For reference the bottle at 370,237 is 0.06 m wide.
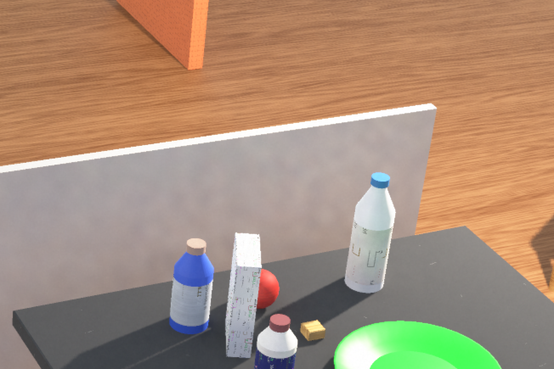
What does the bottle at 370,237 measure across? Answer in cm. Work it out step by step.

Physical size ~ 6.0 cm (your figure)
No estimate is needed, so the answer is 6.0 cm.
